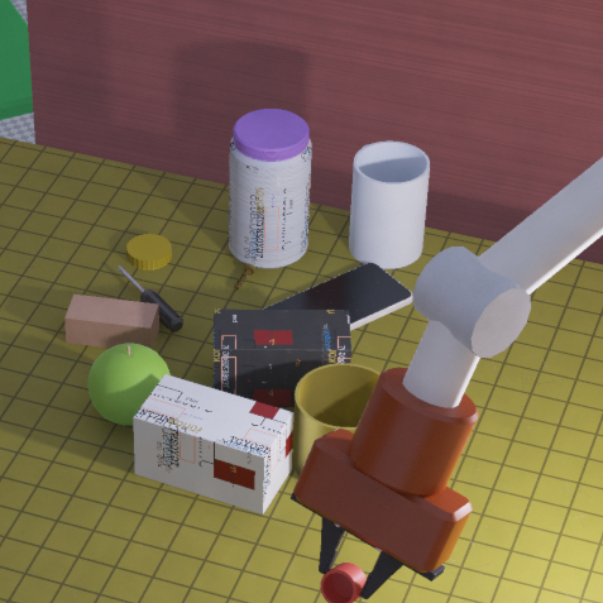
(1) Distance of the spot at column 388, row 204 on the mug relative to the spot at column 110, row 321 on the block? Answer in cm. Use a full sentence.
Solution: The segment joining the spot at column 110, row 321 on the block and the spot at column 388, row 204 on the mug has a length of 31 cm.
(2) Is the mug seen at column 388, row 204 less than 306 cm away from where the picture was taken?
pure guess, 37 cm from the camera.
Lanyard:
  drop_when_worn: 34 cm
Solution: yes
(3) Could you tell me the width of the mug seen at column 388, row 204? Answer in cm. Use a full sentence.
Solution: The mug seen at column 388, row 204 has a width of 7 cm.
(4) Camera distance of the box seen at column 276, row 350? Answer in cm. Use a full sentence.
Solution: The box seen at column 276, row 350 is at a depth of 195 cm.
